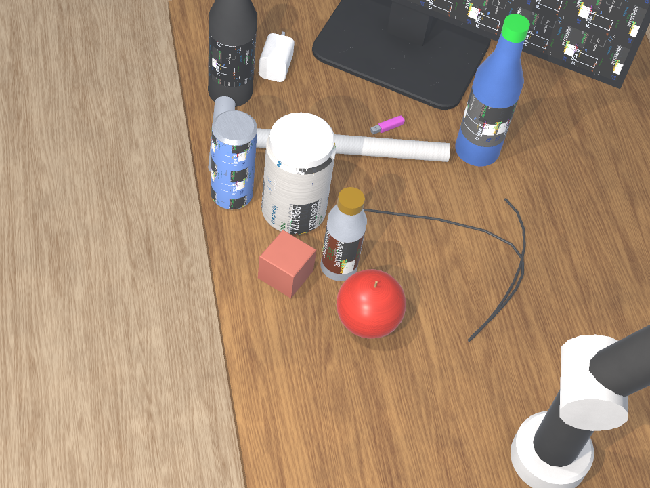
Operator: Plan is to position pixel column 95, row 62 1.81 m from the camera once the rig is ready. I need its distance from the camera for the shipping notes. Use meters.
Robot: Roughly 2.45 m
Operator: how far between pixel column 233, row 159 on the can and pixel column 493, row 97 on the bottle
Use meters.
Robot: Roughly 0.33 m
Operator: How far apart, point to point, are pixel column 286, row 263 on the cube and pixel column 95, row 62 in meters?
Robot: Roughly 1.26 m
